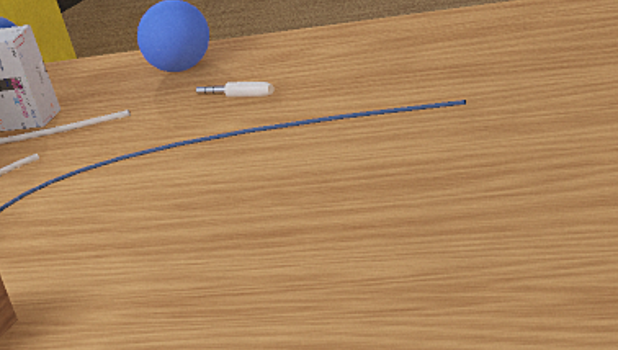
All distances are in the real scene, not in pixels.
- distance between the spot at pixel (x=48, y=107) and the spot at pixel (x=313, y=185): 321 millimetres.
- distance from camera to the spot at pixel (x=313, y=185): 1141 millimetres.
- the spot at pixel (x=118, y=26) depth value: 4366 millimetres.
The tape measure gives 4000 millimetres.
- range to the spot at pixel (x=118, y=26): 4000 millimetres.
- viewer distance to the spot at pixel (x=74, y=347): 945 millimetres.
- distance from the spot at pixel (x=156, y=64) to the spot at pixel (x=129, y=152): 116 millimetres.
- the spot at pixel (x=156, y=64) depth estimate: 1267 millimetres.
